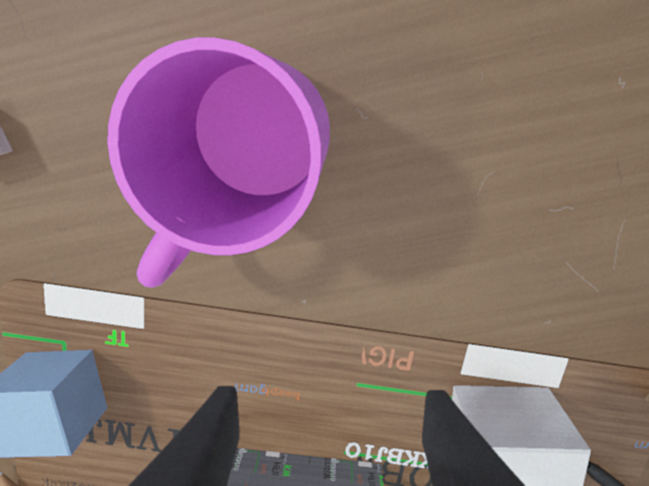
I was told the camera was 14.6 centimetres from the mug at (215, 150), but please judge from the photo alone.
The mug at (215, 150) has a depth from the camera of 21.6 centimetres.
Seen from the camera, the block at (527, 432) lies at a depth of 21.6 centimetres.
